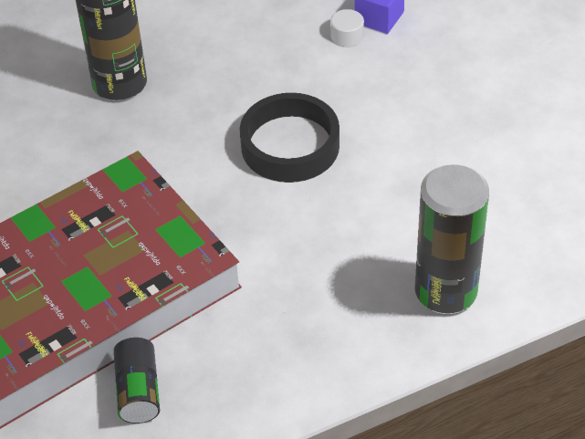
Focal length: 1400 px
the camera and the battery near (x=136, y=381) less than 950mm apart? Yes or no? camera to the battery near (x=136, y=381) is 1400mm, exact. no
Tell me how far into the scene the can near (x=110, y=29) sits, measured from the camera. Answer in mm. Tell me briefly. That's 1624mm.
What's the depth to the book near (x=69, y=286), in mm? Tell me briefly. Depth: 1476mm.
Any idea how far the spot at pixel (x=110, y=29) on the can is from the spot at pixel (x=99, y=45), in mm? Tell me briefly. Straight line: 30mm.
